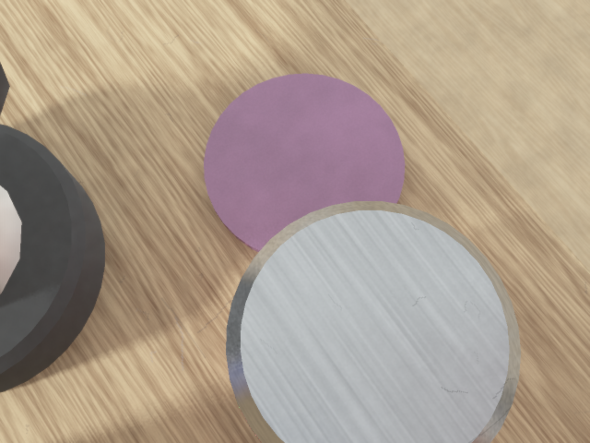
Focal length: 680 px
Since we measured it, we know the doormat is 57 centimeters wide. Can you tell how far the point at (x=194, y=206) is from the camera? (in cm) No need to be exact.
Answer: approx. 29 centimeters
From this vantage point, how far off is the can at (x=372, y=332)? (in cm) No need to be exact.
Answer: approx. 17 centimeters
